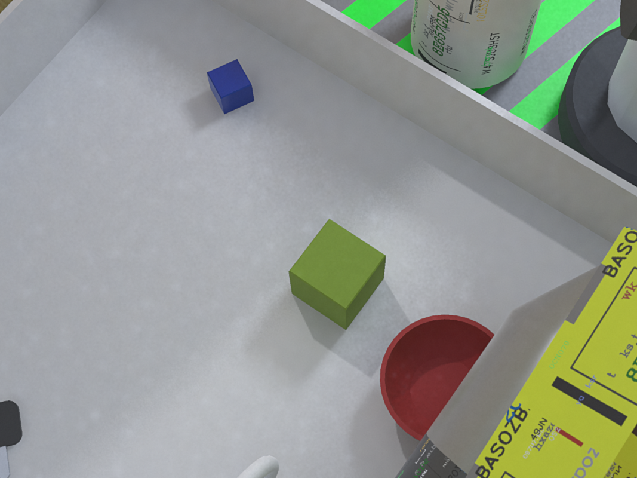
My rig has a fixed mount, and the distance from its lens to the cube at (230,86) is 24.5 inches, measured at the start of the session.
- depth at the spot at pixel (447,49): 23.9 inches
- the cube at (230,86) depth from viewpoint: 24.5 inches
